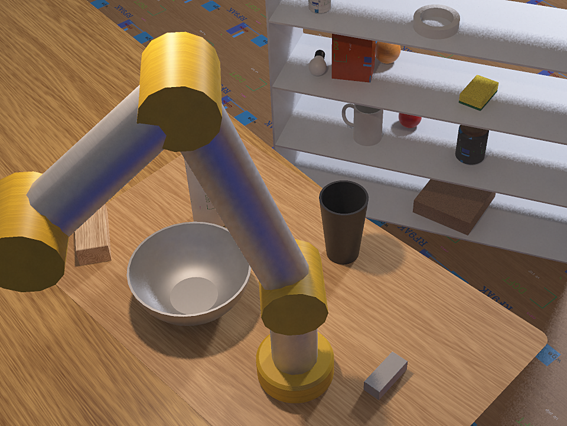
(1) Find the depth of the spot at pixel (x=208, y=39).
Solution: 303.4 cm
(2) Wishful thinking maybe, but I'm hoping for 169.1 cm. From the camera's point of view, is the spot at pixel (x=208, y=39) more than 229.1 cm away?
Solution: yep
